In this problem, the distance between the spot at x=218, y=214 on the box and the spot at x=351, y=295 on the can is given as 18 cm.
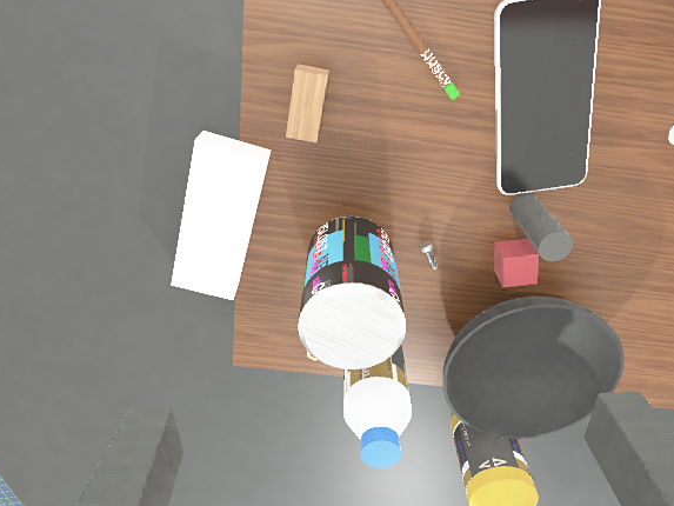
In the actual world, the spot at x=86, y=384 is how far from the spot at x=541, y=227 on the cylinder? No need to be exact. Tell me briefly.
I get 62 cm.
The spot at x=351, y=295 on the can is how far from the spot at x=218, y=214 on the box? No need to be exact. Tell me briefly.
18 cm
